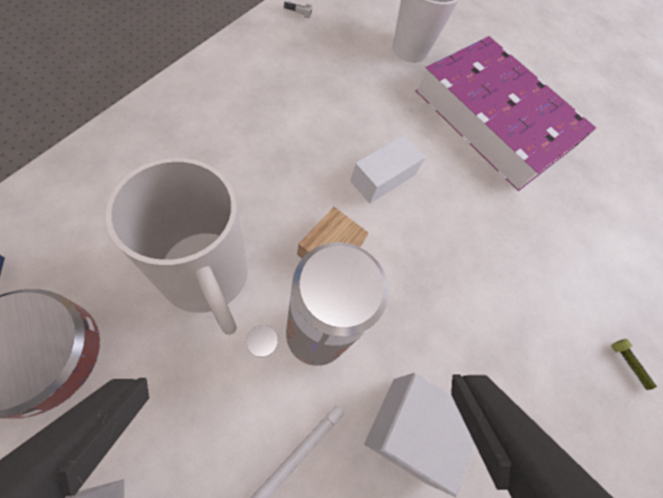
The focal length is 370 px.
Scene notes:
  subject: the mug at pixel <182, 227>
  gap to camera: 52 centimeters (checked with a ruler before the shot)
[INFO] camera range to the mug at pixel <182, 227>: 52 centimeters.
